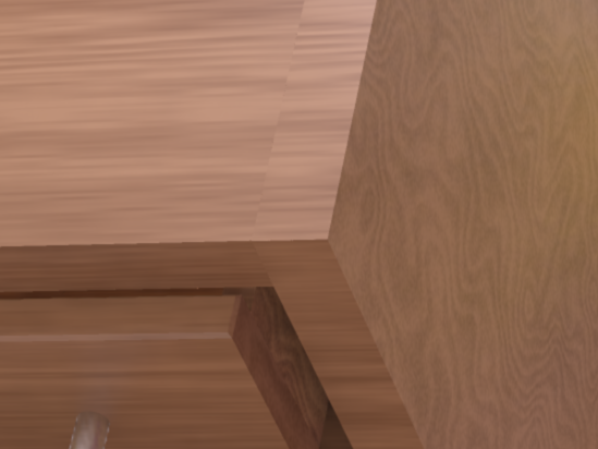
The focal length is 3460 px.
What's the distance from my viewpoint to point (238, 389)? That's 799 millimeters.
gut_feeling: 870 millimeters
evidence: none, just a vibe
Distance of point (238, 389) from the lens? About 799 millimeters.
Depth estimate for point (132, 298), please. That's 796 millimeters.
